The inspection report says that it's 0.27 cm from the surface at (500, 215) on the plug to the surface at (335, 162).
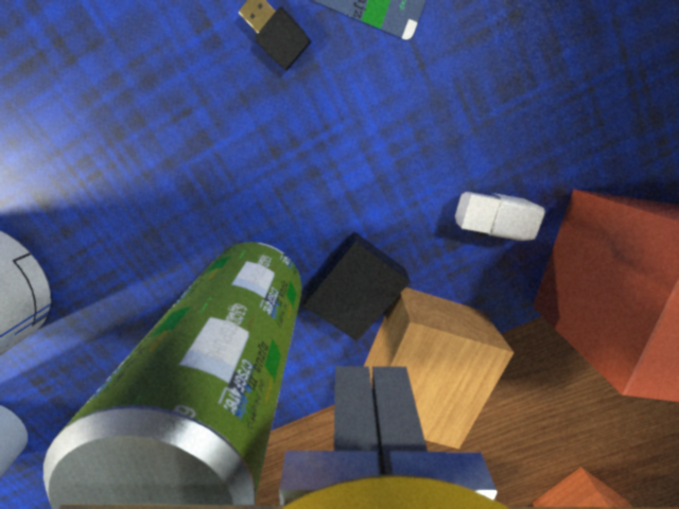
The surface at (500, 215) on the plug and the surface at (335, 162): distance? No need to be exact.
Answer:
0.27 cm can't be right. It looks like about 9 cm.
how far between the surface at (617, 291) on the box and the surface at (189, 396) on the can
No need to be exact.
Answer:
17 cm.
